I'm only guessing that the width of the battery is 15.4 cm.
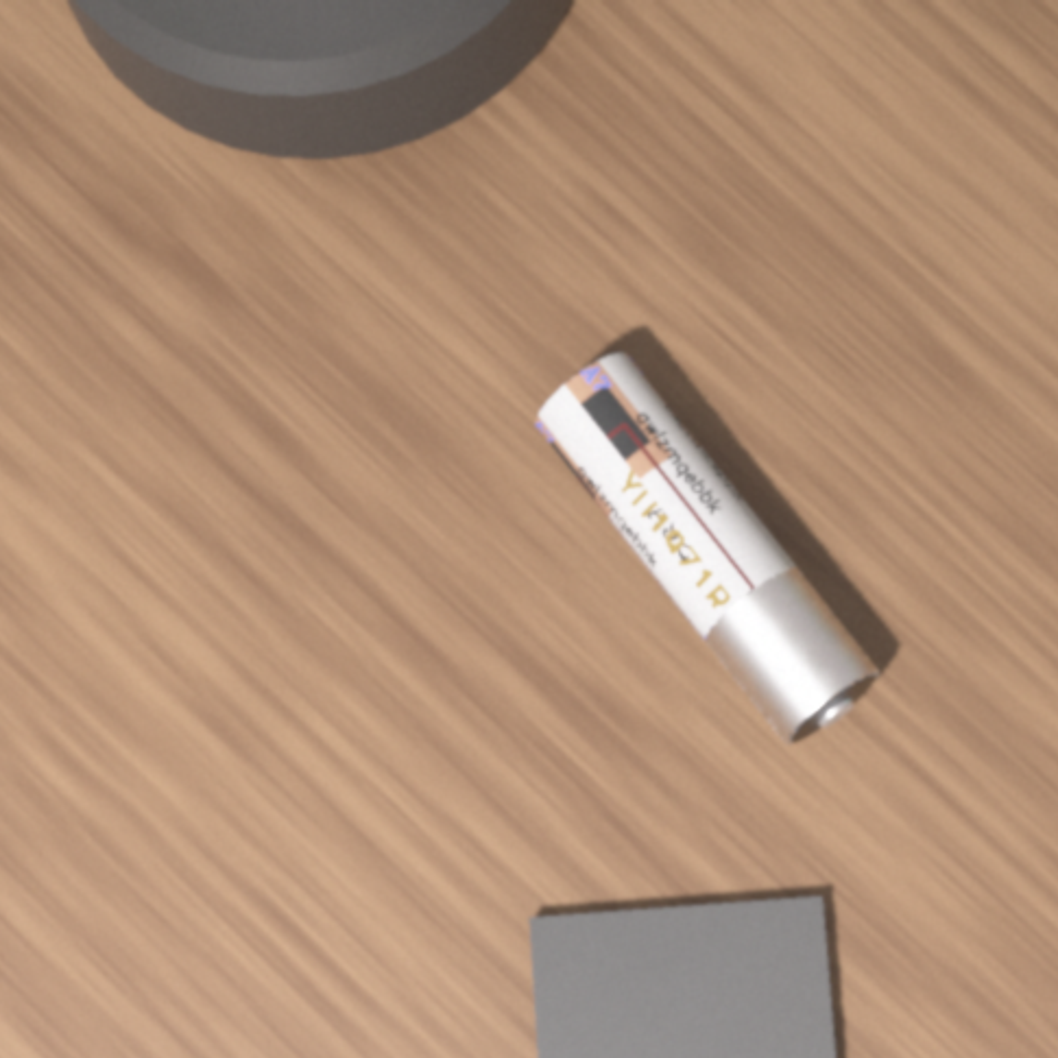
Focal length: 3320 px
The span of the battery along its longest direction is 6.7 cm.
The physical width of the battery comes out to 1.8 cm.
